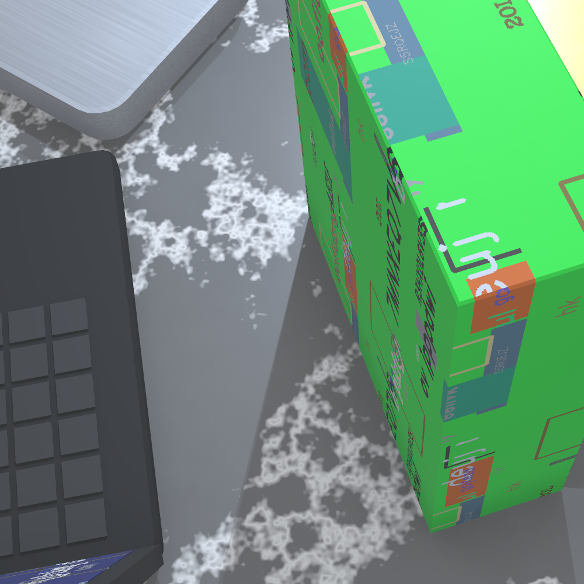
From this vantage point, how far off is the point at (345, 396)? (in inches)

Roughly 18.8 inches.

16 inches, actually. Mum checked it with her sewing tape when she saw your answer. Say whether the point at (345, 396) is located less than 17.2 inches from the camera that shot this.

Yes.

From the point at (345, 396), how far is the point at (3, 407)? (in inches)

Roughly 4.9 inches.

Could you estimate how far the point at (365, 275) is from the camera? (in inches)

Roughly 13.7 inches.

